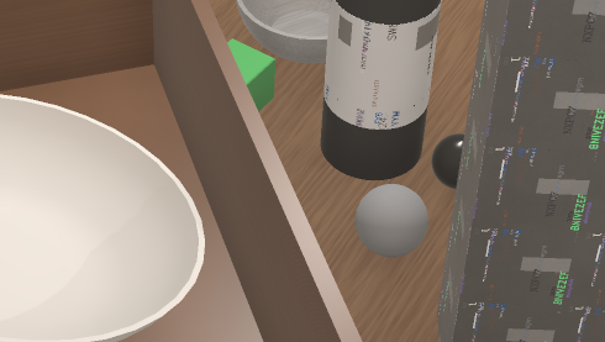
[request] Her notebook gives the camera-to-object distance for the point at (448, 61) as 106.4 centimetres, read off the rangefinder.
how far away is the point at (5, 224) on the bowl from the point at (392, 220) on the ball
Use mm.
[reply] 219mm
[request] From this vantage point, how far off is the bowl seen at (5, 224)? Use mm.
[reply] 828mm
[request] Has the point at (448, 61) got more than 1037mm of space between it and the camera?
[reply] yes
